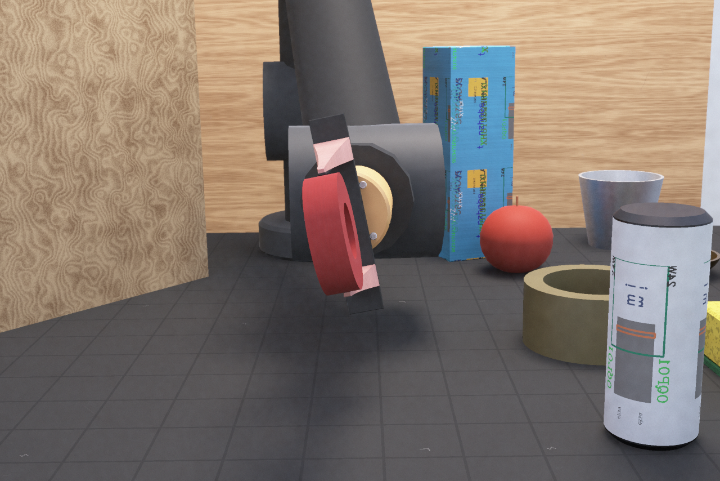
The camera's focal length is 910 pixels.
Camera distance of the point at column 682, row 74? 135.9 cm
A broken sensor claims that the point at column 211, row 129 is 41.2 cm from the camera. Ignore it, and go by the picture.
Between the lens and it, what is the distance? 137.8 cm
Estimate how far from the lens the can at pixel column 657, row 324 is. 49.4 cm
